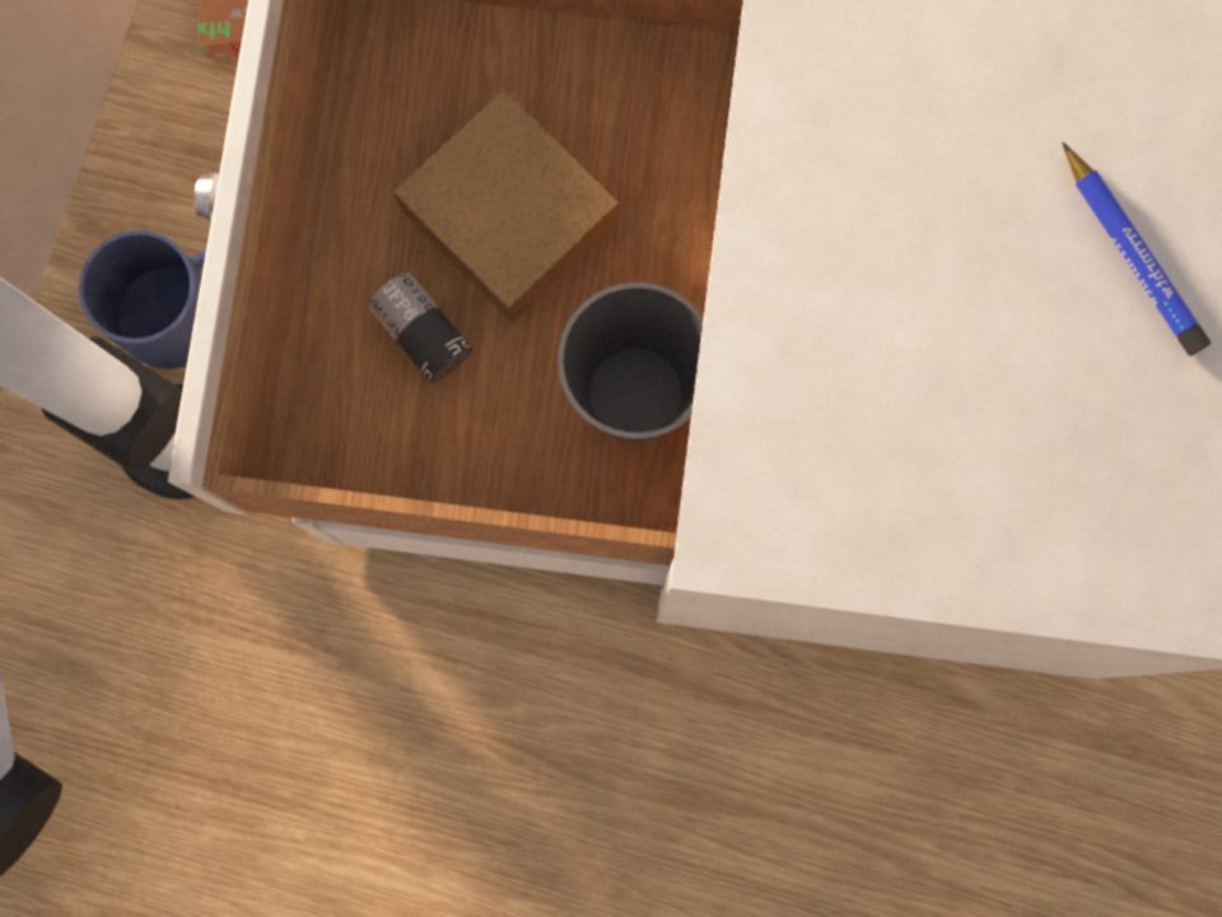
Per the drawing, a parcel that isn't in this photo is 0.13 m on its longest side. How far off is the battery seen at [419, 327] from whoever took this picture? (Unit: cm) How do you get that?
True span ≈ 6.5 cm
Edge pixels: (385, 285), (454, 369)
Span in the image = √((454 - 385)² + (369 - 285)²) = 109 px
Focal length ≈ 1720 px
Distance from the camera = focal length × true span / span in the image = 1720 × 6.5 / 109 = 102.6 cm
